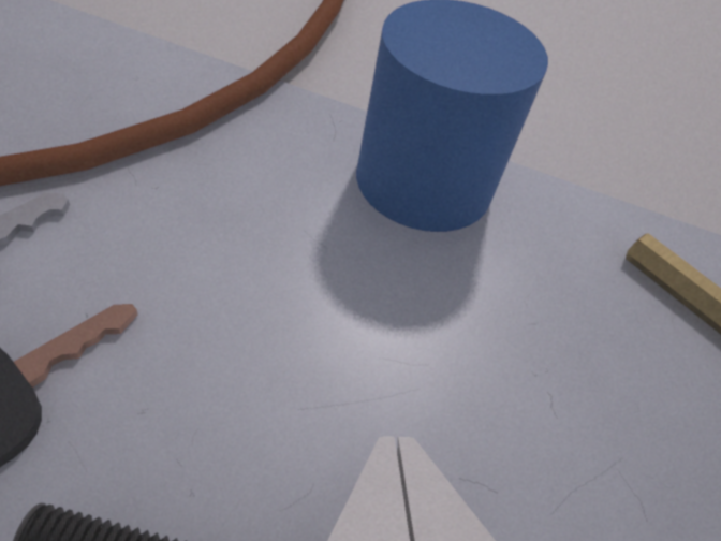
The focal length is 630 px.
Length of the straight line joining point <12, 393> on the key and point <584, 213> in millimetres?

Straight line: 145 mm.

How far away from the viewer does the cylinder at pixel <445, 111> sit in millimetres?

I'd estimate 135 mm.

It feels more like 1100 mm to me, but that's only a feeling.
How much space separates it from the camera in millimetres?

I'd estimate 135 mm.

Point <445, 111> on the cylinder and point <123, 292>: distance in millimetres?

I'd say 80 mm.

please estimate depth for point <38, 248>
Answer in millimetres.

142 mm.

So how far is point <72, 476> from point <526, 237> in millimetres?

About 118 mm.

